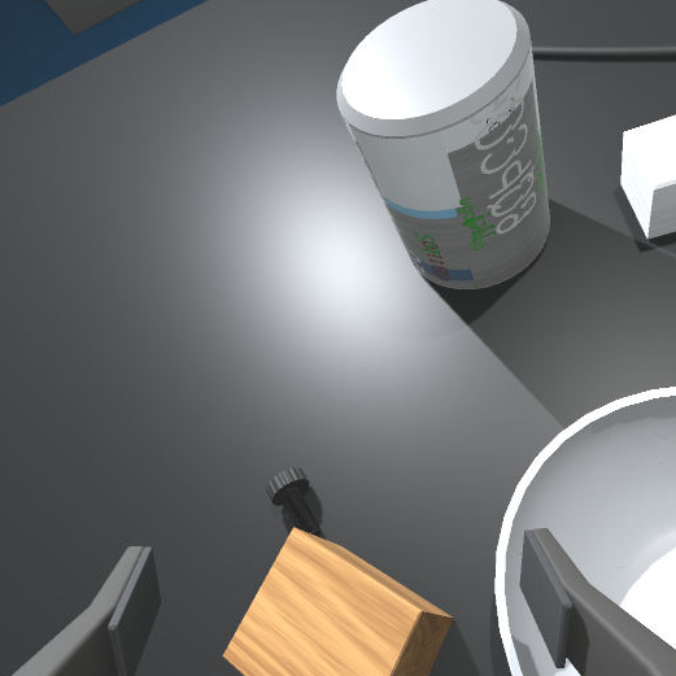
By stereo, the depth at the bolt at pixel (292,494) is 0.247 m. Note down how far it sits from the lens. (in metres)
0.247

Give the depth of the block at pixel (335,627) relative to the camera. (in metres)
0.18

